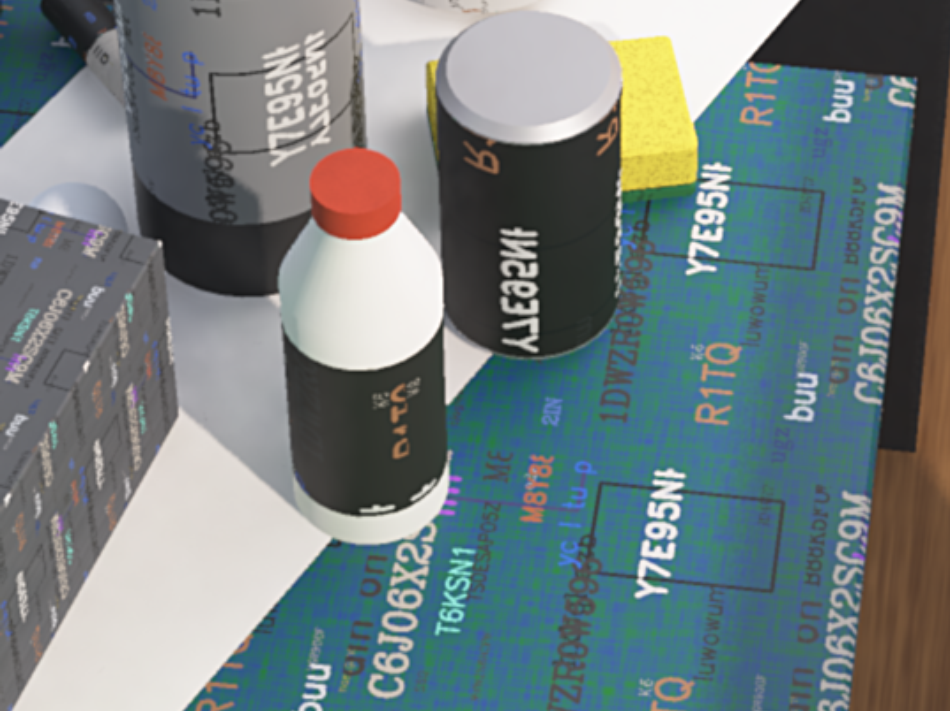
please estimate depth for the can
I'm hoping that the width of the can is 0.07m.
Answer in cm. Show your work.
Physical span ≈ 6.4 cm
Edge pixels: (439, 184), (620, 184)
Span in pixels = 620 − 439 = 181 px
Focal length ≈ 4130 px
Depth = focal length × physical span ÷ span in pixels = 4130 × 6.4 ÷ 181 = 146.0 cm
